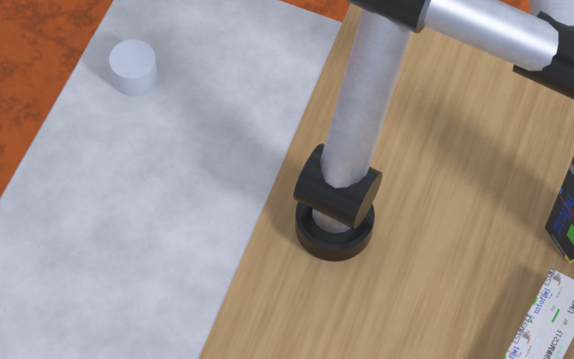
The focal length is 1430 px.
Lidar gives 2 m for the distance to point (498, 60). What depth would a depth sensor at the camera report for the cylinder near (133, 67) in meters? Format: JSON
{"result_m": 1.93}
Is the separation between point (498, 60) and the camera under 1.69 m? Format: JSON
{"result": false}
